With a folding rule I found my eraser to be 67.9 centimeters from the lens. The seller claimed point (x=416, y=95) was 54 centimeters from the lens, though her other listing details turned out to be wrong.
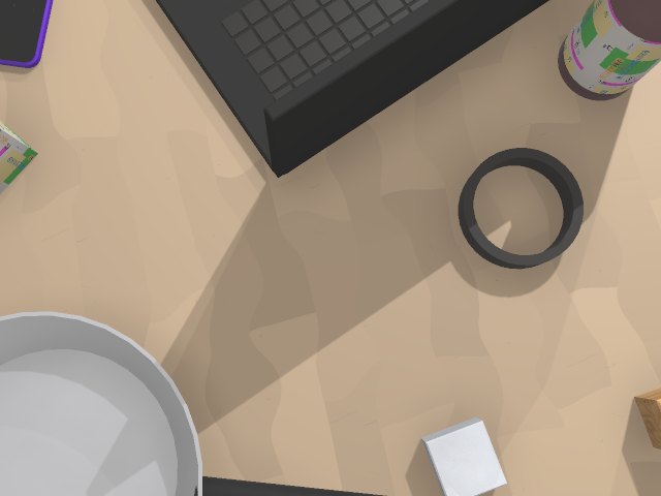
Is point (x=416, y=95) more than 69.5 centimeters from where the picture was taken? No.
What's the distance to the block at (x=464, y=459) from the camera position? 49.5 centimeters.
